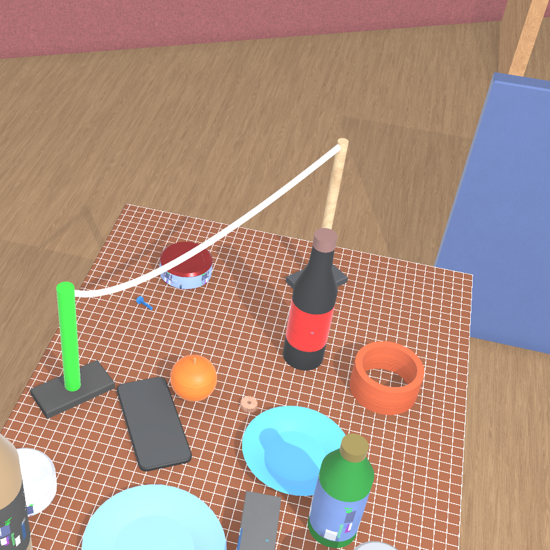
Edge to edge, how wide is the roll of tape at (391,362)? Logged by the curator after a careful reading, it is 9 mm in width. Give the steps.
9 mm can't be right, so I'll go by the picture.
Distance ≈ 119.2 cm
Edge pixels: (353, 367), (419, 389)
Span in pixels = √((419 - 353)² + (389 - 367)²) = 70 px
Focal length ≈ 870 px
Actual span = distance × span in pixels / focal length = 119.2 × 70 / 870 = 9.6 cm
